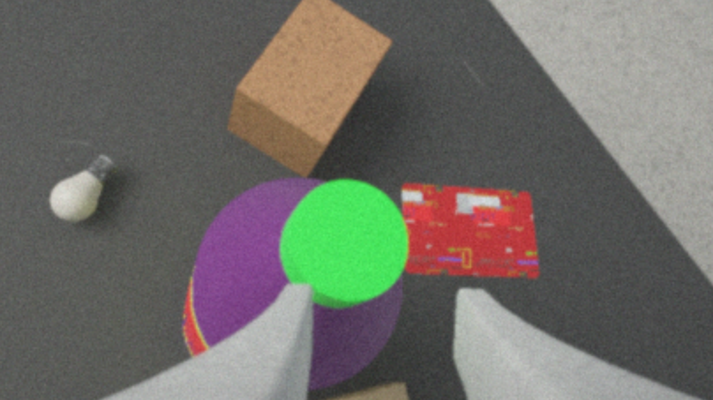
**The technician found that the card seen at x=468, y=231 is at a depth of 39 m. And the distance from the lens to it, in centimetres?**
That 39 m doesn't fit this picture. I'd estimate 38.6 cm.

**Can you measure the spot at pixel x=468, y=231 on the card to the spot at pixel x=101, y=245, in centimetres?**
20.6 cm

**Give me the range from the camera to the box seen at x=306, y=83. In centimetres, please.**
32.3 cm

